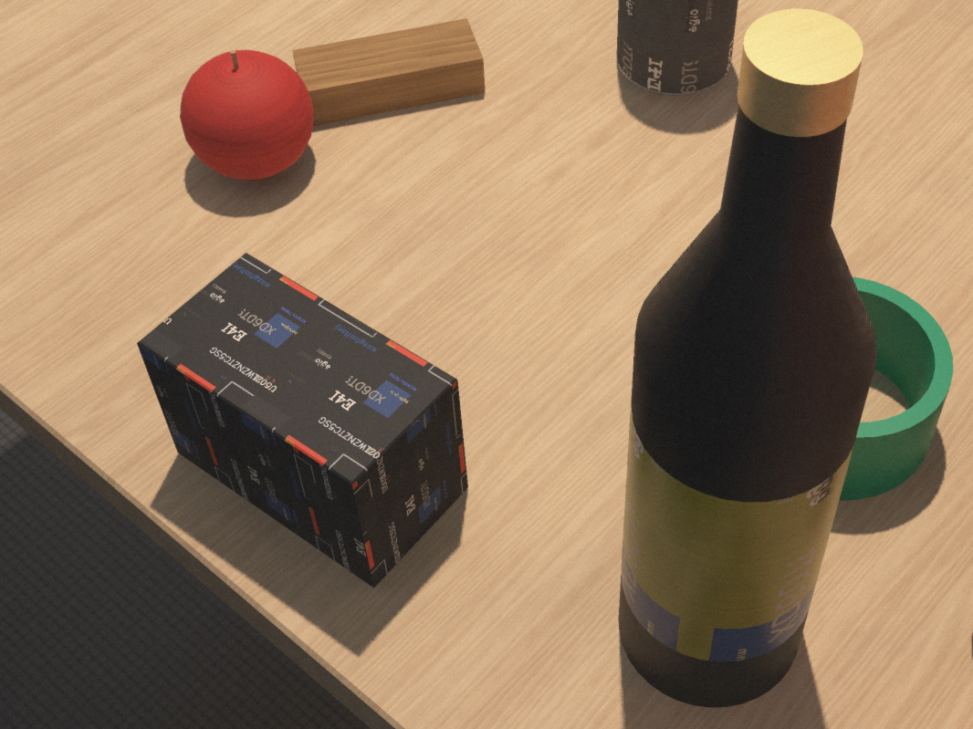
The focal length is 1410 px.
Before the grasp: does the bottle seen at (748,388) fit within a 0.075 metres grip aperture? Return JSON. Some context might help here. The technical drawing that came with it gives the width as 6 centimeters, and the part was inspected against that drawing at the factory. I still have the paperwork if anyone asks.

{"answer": true}

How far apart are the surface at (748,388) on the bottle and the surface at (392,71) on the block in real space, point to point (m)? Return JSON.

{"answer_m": 0.346}

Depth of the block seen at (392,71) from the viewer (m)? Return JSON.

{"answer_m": 0.631}

